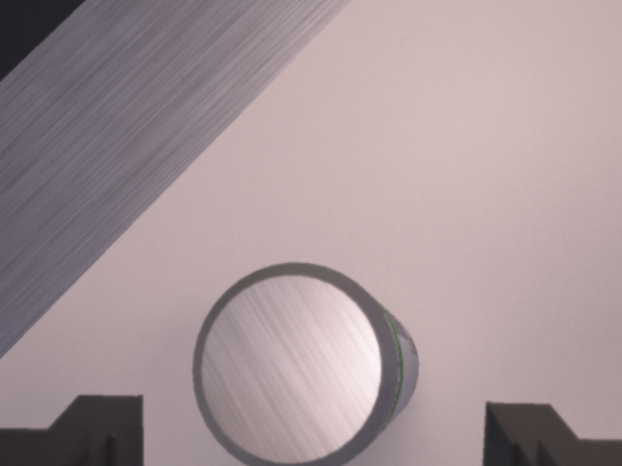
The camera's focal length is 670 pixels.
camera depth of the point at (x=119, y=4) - 35.4 centimeters
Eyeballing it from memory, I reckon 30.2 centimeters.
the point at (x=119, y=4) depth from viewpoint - 35.4 centimeters
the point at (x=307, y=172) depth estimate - 31.6 centimeters
